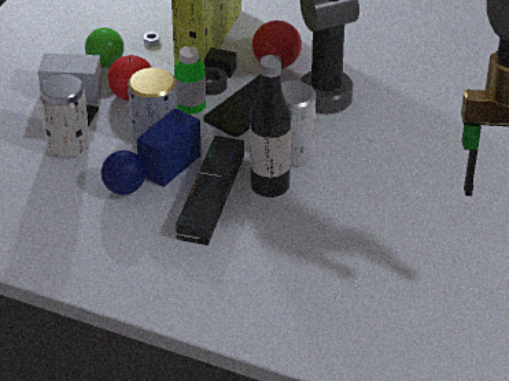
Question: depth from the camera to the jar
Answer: 2.07 m

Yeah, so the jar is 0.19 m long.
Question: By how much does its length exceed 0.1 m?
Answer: 0.09 m

